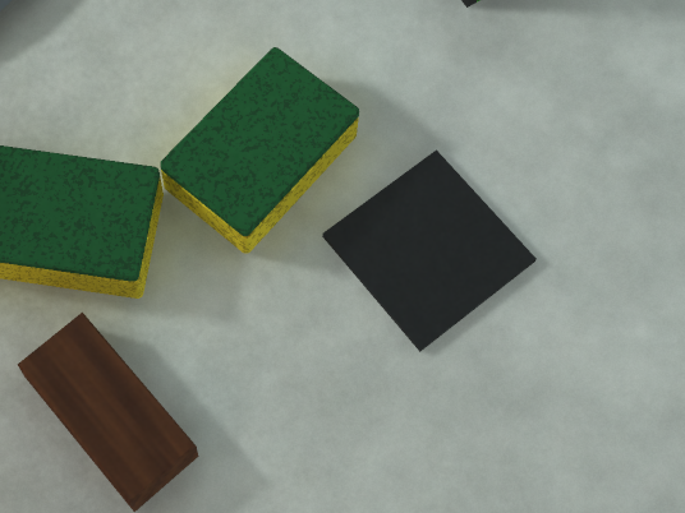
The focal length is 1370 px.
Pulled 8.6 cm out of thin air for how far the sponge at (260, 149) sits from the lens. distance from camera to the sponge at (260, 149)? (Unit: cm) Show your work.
Real span ≈ 9.3 cm
Opposite edges: (197, 215), (321, 80)
Apparent span = √((321 − 197)² + (215 − 80)²) = 183 px
Distance = focal length × real span / apparent span = 1370 × 9.3 / 183 = 69.6 cm
